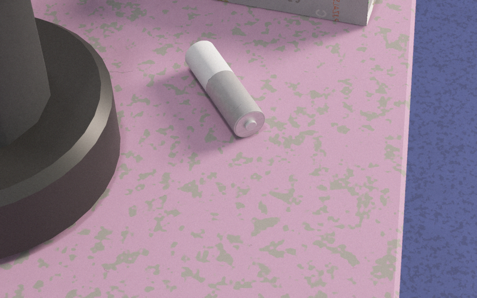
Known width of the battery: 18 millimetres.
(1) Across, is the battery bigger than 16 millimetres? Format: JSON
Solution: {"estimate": true}
